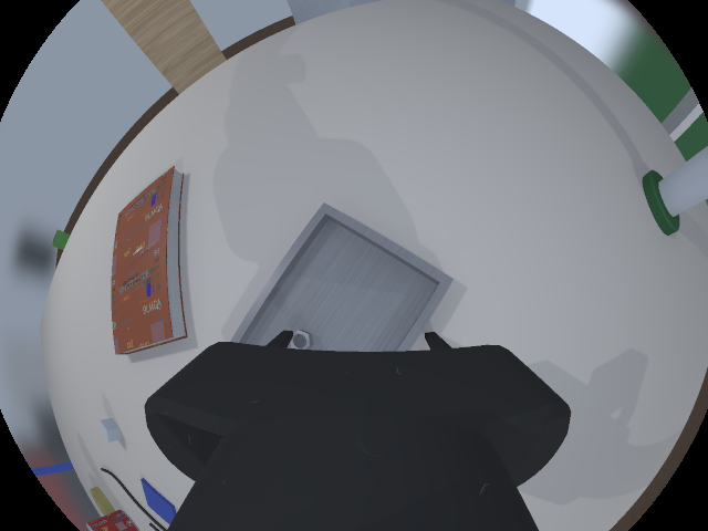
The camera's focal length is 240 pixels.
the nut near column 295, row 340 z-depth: 14.6 centimetres
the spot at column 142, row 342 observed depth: 15.1 centimetres
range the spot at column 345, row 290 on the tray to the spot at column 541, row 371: 15.3 centimetres
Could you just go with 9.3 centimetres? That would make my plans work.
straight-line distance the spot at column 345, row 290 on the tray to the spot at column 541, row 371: 15.3 centimetres
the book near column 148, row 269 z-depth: 16.7 centimetres
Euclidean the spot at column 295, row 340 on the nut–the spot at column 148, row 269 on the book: 16.5 centimetres
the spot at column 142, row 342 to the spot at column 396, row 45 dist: 45.5 centimetres
